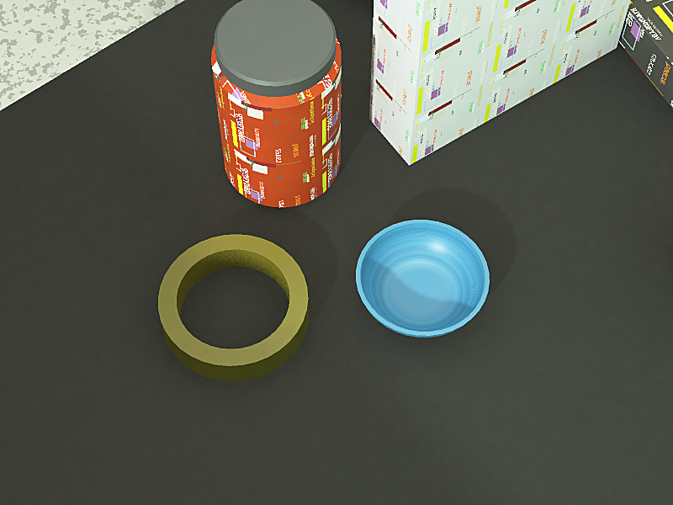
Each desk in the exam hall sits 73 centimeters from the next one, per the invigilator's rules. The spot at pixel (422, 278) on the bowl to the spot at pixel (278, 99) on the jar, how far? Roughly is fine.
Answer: 17 centimeters
